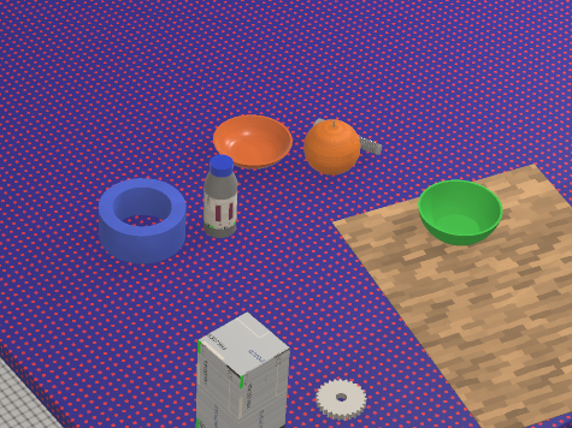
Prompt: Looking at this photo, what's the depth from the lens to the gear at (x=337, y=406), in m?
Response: 2.4 m

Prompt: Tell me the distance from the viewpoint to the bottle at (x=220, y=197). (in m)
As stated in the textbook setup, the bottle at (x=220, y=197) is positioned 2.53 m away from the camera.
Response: 2.53 m

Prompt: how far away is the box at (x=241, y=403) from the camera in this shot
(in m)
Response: 2.16 m

